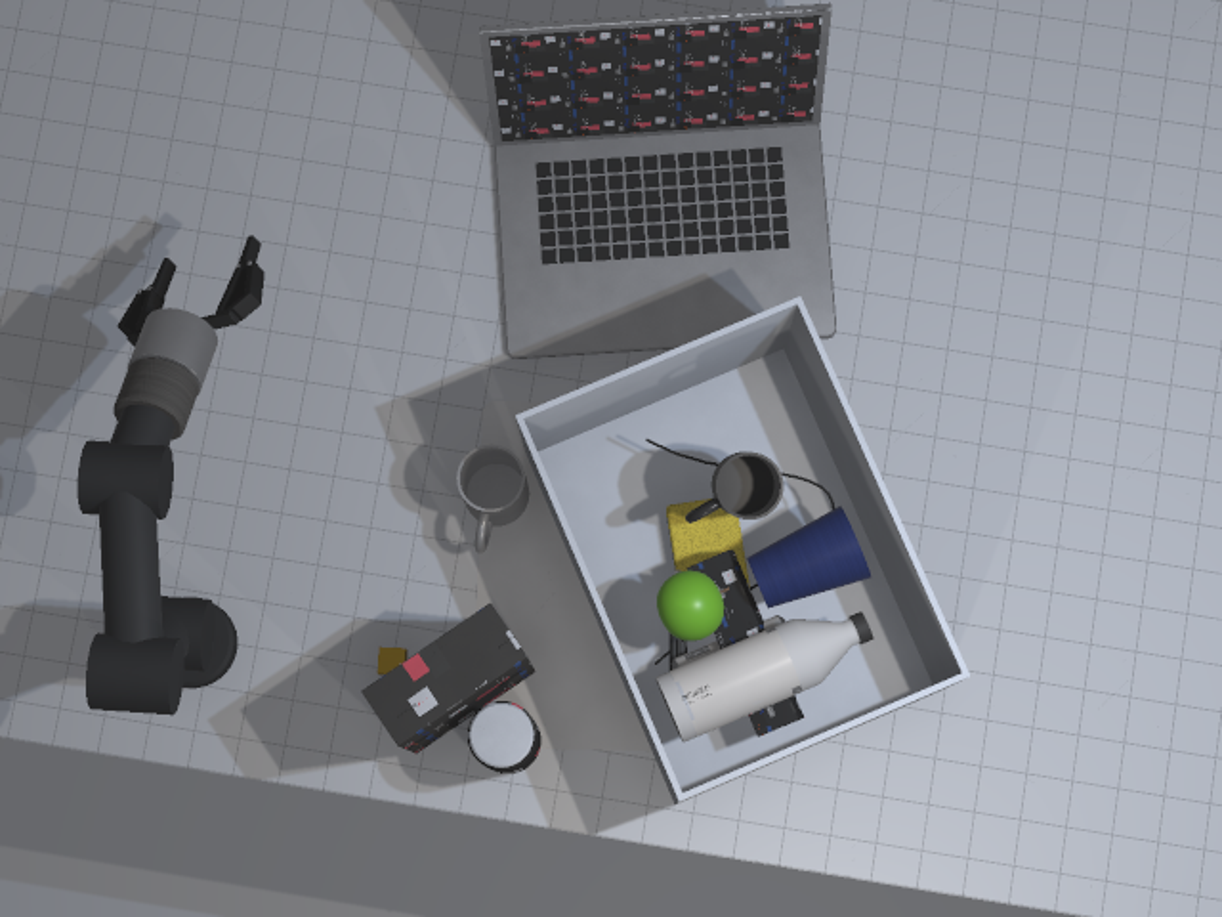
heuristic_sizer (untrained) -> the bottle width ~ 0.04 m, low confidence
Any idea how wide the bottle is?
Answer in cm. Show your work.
Distance ~ 237.7 cm
Edges: (754, 634), (782, 699)
Span in the image = sqrt((782 - 754)**2 + (699 - 634)**2) = 71 px
Focal length ~ 2440 px
True span = distance * span in the image / focal length = 237.7 * 71 / 2440 = 6.9 cm
